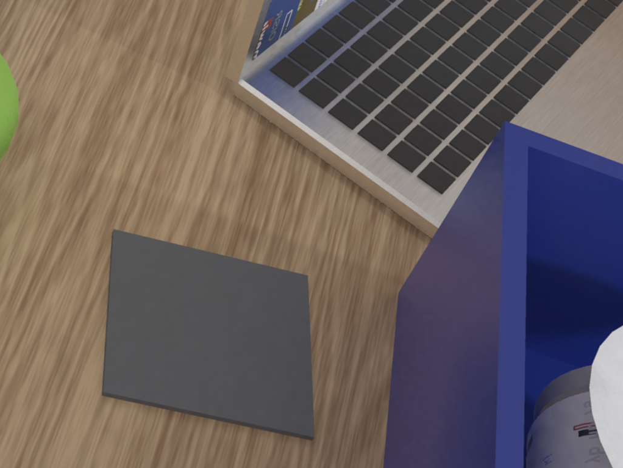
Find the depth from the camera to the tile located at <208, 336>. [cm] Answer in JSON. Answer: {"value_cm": 80.8}
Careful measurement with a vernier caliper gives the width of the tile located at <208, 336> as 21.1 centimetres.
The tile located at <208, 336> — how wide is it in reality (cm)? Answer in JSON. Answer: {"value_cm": 21.1}
